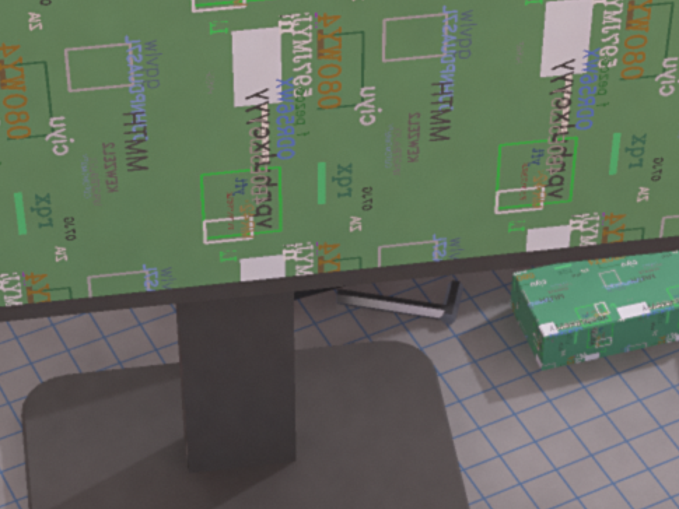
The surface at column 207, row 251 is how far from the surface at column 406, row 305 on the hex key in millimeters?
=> about 235 mm
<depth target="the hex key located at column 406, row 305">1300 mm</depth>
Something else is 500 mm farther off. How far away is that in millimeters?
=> 1800 mm
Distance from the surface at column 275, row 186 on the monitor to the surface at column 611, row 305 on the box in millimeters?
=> about 273 mm
